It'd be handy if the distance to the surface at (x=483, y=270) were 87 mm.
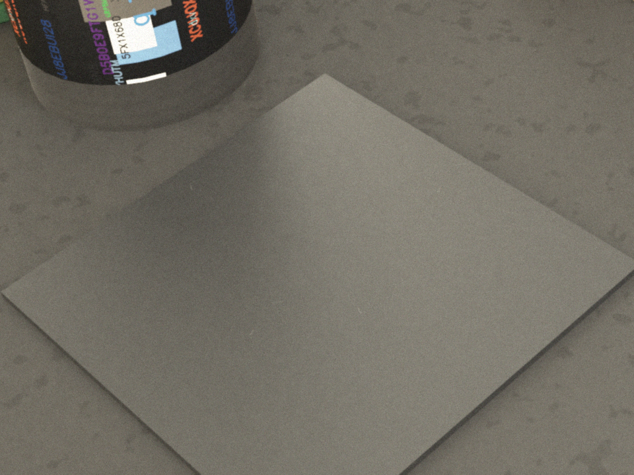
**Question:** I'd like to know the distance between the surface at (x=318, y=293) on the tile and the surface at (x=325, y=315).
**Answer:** 6 mm

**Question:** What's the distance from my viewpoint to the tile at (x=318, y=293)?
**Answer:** 290 mm

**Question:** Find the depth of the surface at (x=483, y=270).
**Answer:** 289 mm

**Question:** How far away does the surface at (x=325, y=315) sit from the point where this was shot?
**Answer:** 285 mm

